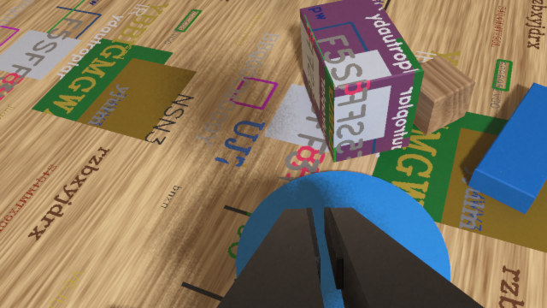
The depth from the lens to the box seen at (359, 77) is 21.9 centimeters.
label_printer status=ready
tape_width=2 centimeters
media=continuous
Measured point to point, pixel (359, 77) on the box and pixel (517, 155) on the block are 9.3 centimeters apart.
